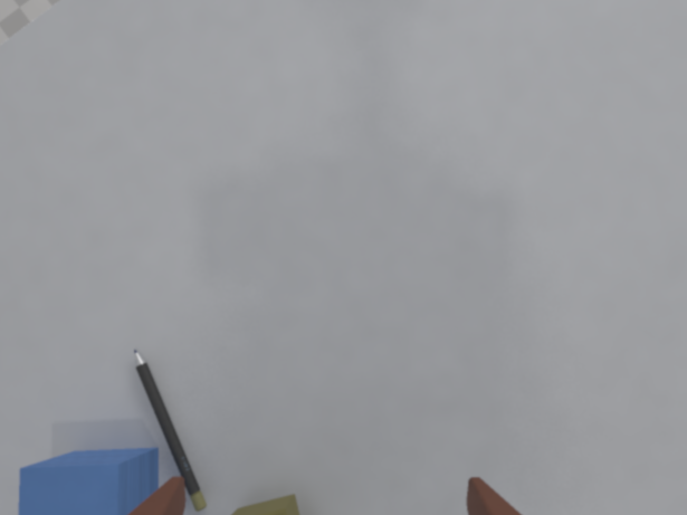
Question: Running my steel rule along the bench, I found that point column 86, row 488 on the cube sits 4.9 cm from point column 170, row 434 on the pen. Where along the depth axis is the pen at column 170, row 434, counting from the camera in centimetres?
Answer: 29.7 centimetres.

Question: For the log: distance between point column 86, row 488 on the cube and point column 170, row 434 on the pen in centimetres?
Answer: 4.9 centimetres.

